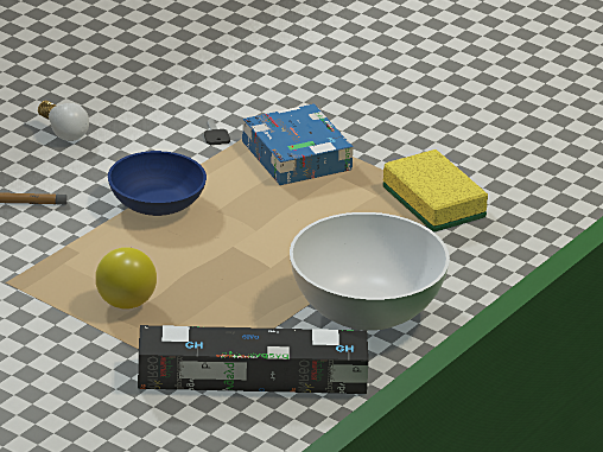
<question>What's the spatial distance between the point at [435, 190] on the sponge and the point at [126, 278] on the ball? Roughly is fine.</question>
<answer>0.3 metres</answer>
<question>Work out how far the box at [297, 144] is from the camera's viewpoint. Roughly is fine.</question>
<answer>3.1 metres</answer>
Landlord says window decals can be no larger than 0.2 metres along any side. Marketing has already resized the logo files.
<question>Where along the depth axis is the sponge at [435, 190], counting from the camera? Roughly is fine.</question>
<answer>3 metres</answer>
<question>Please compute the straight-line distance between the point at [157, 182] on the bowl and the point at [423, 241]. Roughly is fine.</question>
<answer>0.3 metres</answer>
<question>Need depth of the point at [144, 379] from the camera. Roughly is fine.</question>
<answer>2.8 metres</answer>
